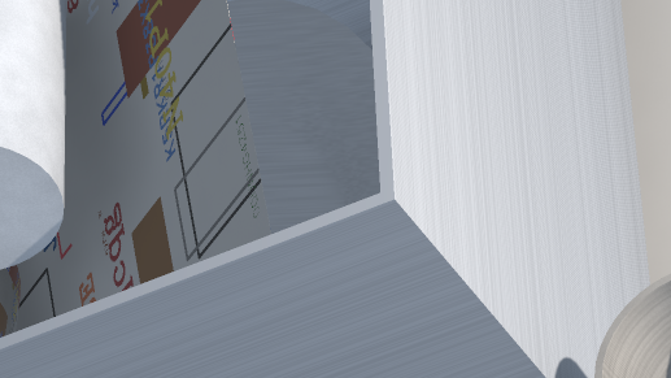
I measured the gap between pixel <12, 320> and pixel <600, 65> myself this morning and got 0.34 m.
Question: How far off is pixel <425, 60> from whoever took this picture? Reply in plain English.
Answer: Along the camera's viewing axis, pixel <425, 60> is 2.26 m out.

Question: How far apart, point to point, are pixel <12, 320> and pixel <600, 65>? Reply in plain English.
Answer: The straight-line distance between pixel <12, 320> and pixel <600, 65> is 0.34 m.

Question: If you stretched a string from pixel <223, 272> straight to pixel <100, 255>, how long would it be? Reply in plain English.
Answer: Between pixel <223, 272> and pixel <100, 255>, the distance is 0.26 m.

